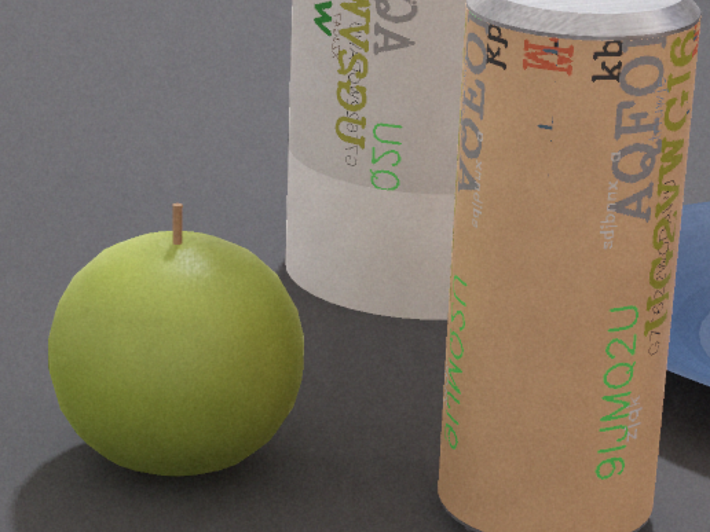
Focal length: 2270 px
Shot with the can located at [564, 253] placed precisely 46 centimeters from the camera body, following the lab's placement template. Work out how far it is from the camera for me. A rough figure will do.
46 centimeters
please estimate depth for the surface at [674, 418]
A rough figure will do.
56 centimeters
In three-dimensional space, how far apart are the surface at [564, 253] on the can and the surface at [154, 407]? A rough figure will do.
10 centimeters
